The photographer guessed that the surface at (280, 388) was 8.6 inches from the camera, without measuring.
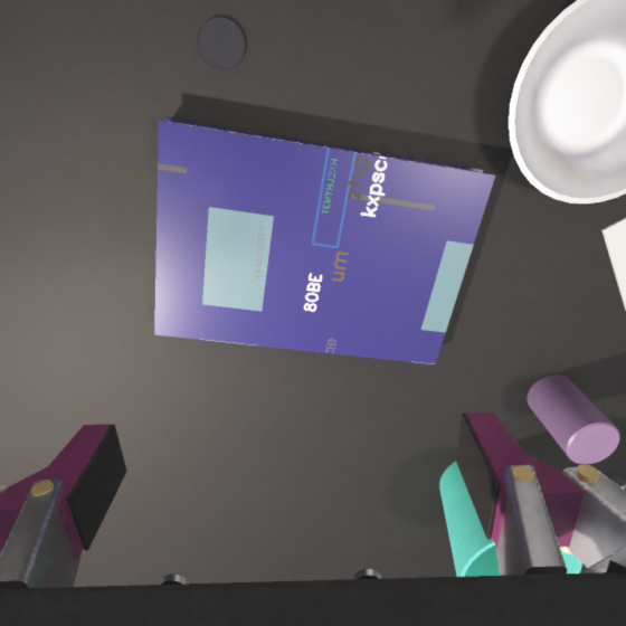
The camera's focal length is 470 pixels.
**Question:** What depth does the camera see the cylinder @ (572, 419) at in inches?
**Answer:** ~12.9 inches

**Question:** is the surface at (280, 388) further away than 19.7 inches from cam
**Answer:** no

